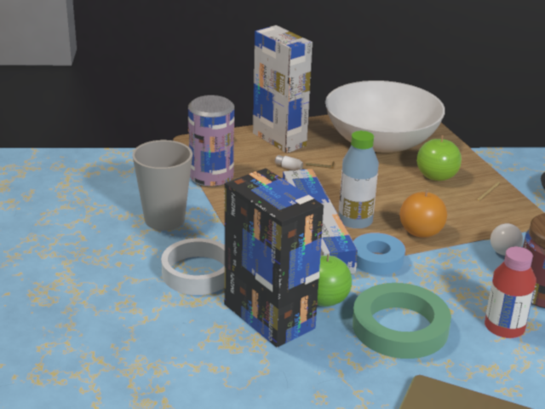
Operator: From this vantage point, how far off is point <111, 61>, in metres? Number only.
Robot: 3.582
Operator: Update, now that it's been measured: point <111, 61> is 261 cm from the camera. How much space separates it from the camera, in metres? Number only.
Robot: 2.61
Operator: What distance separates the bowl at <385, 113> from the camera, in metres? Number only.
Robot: 1.156
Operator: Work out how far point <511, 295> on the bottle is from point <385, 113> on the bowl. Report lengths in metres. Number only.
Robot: 0.416
